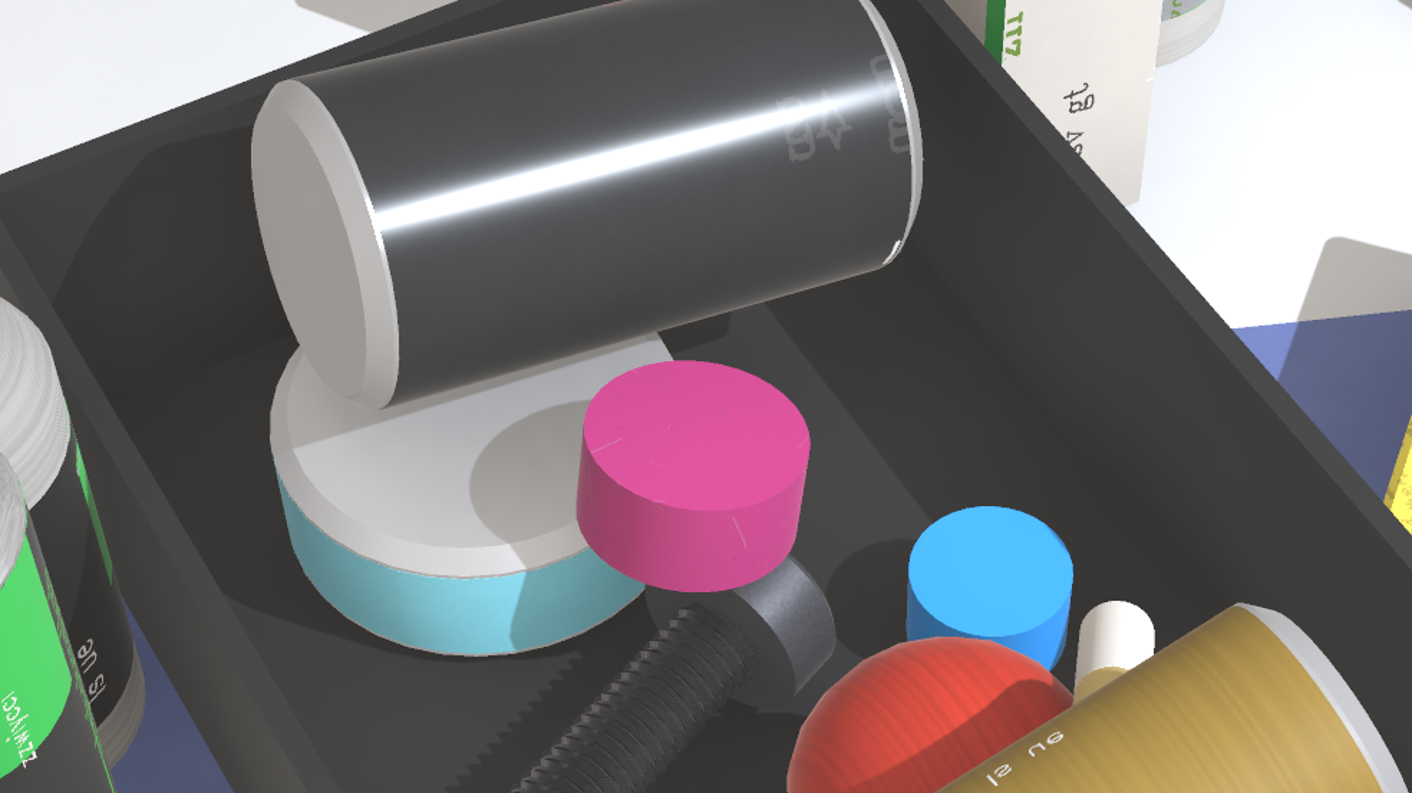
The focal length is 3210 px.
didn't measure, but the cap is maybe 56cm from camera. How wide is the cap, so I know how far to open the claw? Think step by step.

Depth ≈ 61.7 cm
Opposite edges: (579, 460), (802, 492)
Size in the image = √((802 − 579)² + (492 − 460)²) = 225 px
True size = depth × size in the image ÷ focal length = 61.7 × 225 ÷ 3210 = 4.3 cm
